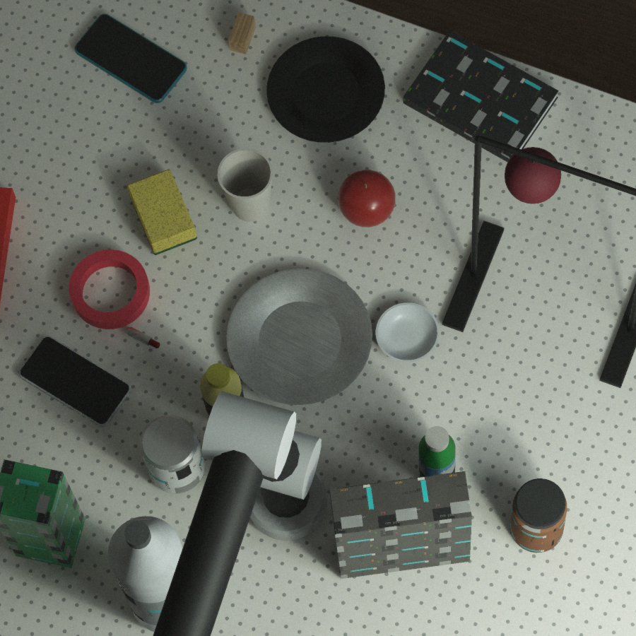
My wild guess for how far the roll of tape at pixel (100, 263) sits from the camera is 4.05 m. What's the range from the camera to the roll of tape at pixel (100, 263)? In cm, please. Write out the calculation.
Physical size ~ 10.4 cm
Edge pixels: (72, 301), (146, 277)
Apparent size = sqrt((146 - 72)**2 + (301 - 277)**2) = 78 px
Focal length ~ 2400 px
Distance = focal length * physical size / apparent size = 2400 * 10.4 / 78 = 320.0 cm
